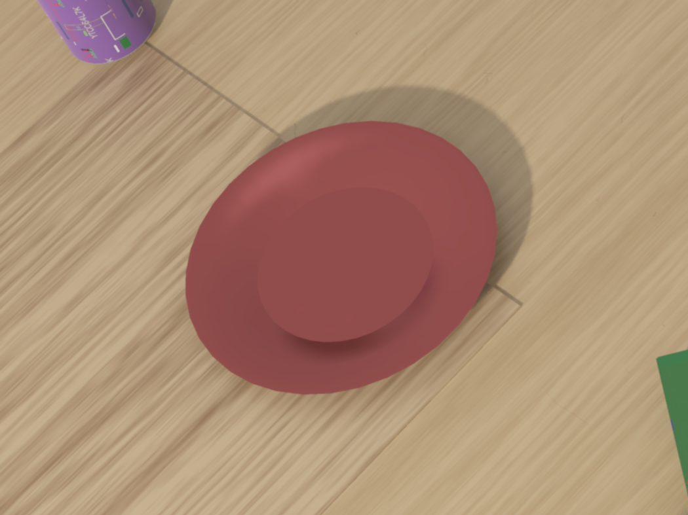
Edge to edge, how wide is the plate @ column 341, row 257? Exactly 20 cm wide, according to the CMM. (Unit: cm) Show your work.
Physical size = 20.0 cm, as given
No estimate is needed, so the answer is 20.0 cm.
